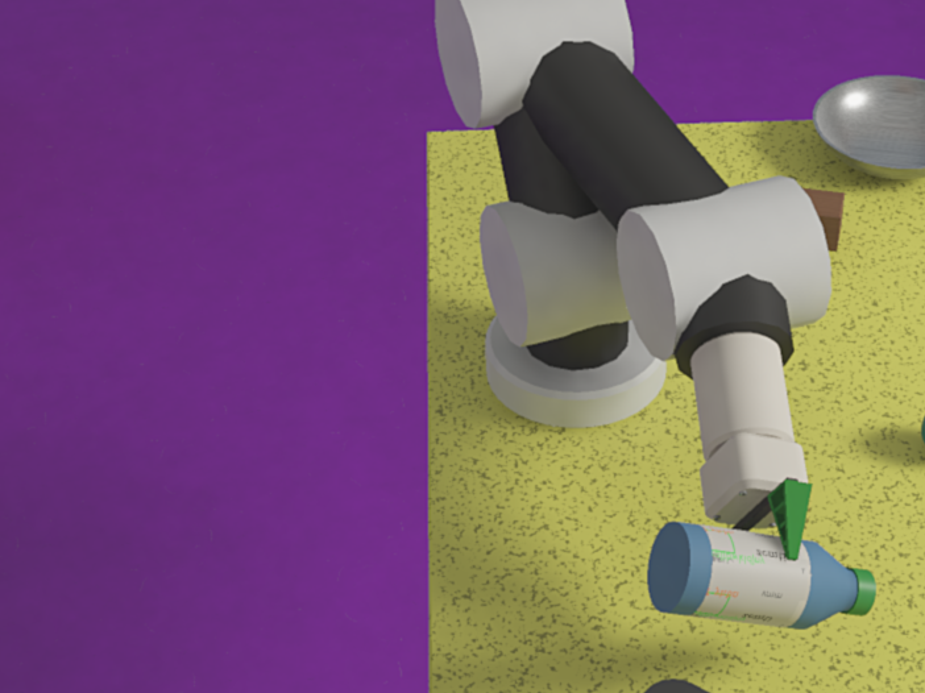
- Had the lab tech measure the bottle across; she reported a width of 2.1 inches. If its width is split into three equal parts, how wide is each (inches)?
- 0.7 inches.
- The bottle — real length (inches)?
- 5.7 inches.
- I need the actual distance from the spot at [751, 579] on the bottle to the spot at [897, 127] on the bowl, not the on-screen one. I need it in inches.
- 27.3 inches.
